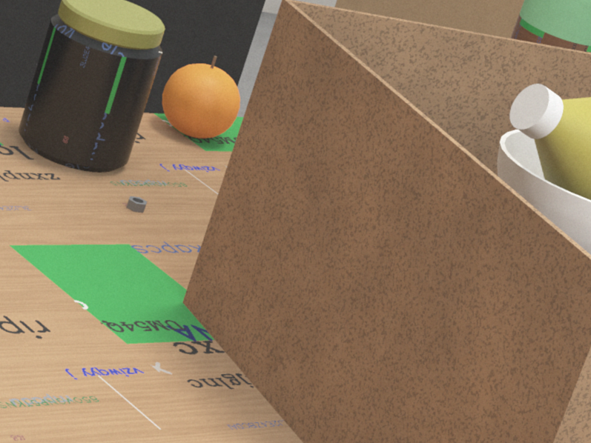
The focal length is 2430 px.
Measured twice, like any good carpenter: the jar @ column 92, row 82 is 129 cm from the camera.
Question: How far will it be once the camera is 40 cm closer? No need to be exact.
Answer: 89 cm.

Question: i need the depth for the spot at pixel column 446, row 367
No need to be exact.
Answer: 99 cm.

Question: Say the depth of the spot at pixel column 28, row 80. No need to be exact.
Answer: 164 cm.

